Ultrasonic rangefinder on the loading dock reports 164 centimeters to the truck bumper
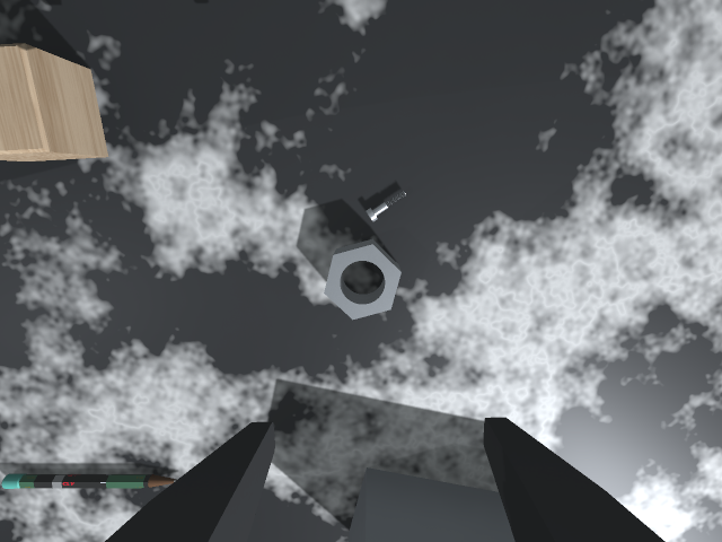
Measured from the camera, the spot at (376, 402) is 26 centimeters away.
